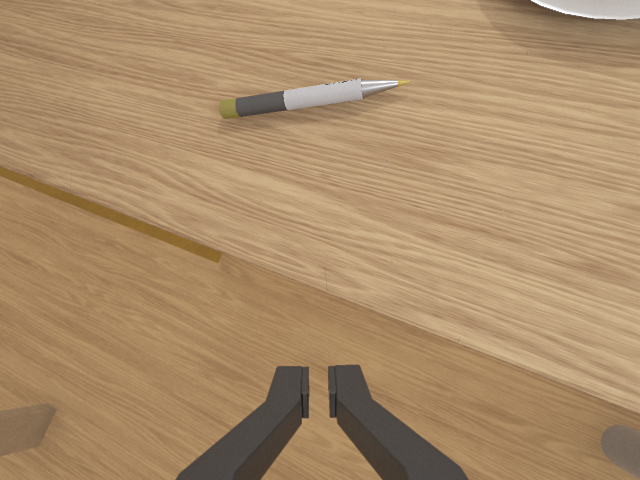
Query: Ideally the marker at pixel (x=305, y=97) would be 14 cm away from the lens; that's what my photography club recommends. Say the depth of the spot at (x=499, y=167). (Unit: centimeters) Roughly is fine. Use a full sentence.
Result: The distance from the camera to the spot at (x=499, y=167) is 26 cm.
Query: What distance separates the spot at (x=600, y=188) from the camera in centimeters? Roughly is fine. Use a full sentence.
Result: The z-distance from the camera to the spot at (x=600, y=188) is 24 cm.
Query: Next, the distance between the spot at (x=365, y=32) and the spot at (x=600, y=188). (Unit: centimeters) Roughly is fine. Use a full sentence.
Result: The vector from the spot at (x=365, y=32) to the spot at (x=600, y=188) has a length of 20 cm.
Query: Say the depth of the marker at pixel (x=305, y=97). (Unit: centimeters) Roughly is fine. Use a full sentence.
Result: Seen from the camera, the marker at pixel (x=305, y=97) lies at a depth of 29 cm.
